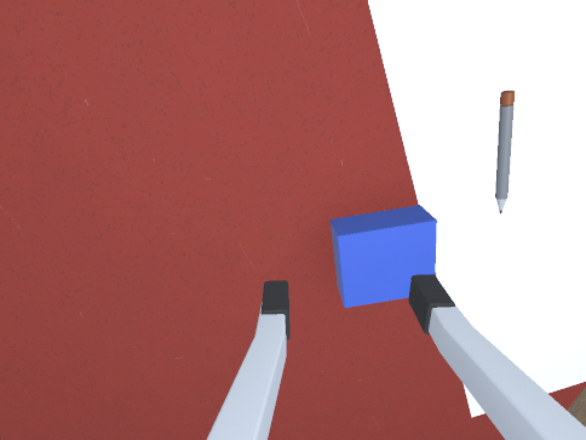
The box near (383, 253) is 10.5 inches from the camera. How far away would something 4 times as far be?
42 inches

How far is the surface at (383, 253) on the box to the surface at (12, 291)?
about 12.6 inches

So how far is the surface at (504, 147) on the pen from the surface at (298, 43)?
about 7.1 inches

